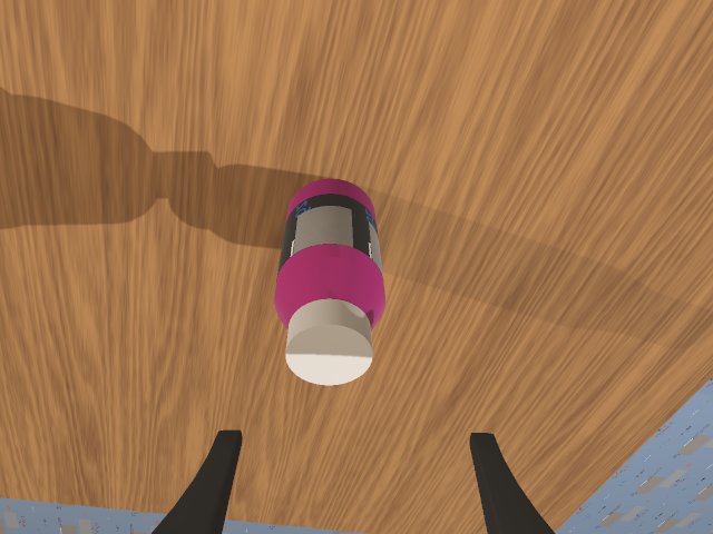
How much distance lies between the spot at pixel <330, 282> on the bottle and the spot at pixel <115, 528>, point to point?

206 cm.

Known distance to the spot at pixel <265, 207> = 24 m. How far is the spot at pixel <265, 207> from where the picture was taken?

I think there's been a mix-up: it looks like 24 cm, not 24 m.

